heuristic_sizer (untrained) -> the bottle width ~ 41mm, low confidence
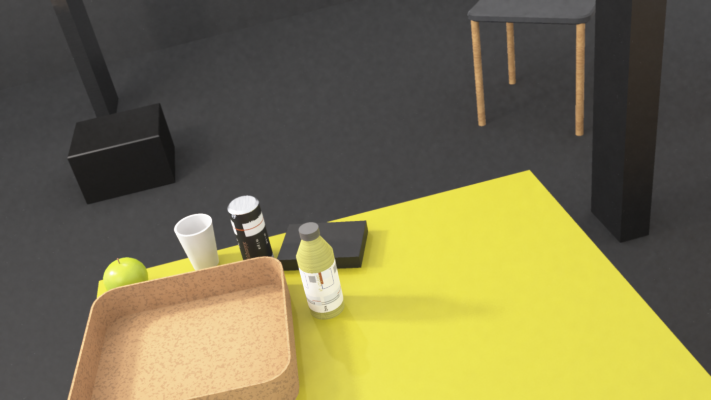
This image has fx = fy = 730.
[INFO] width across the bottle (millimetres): 55
